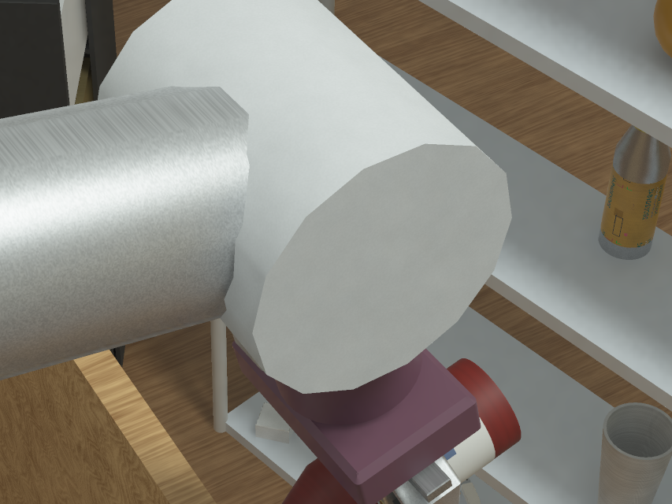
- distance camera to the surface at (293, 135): 53 cm
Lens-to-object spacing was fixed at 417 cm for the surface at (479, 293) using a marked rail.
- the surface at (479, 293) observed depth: 417 cm
